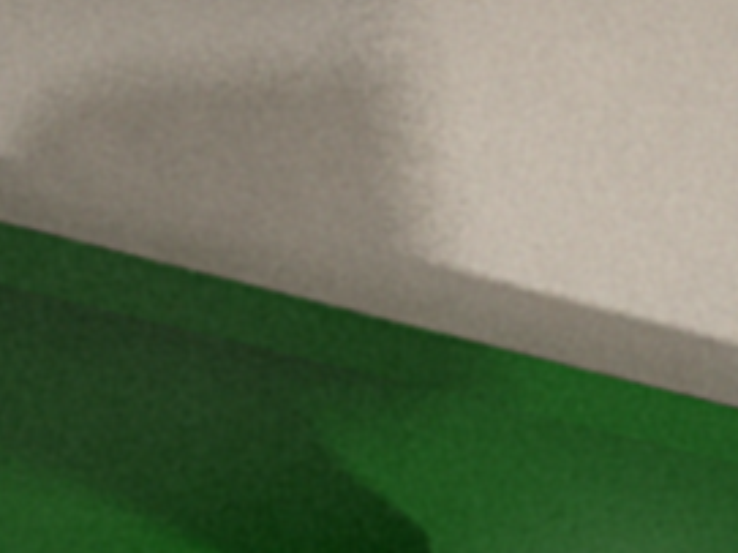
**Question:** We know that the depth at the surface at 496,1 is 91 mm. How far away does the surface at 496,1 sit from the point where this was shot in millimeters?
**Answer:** 91 mm.

